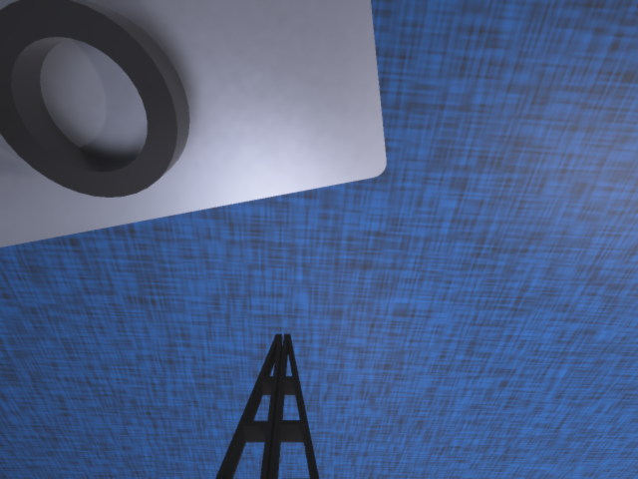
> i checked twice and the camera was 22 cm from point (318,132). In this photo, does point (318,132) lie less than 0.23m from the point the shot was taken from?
Yes.
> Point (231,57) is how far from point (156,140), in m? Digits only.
0.065
